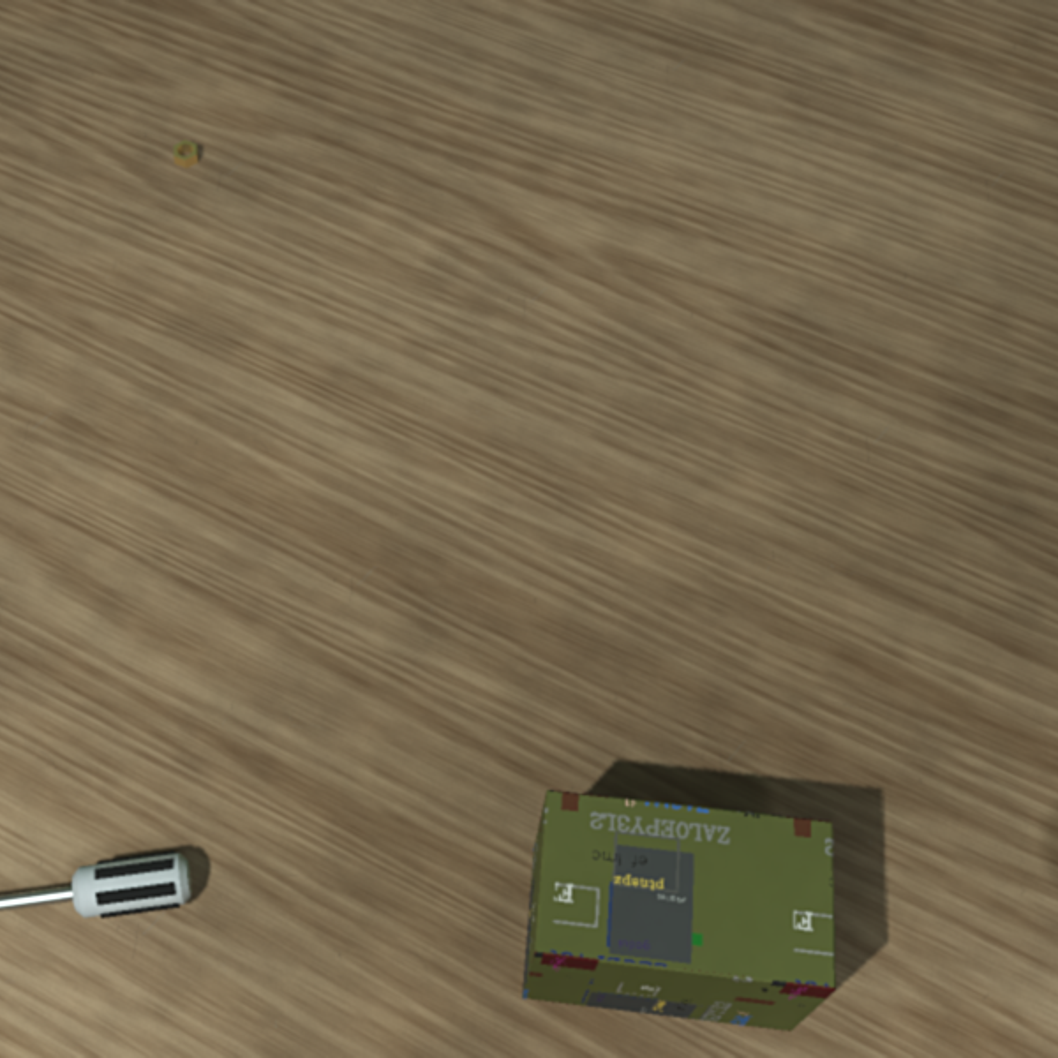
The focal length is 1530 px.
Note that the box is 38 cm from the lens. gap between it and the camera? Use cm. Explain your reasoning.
Depth = 38.0 cm (as stated)
Answer: 38.0 cm
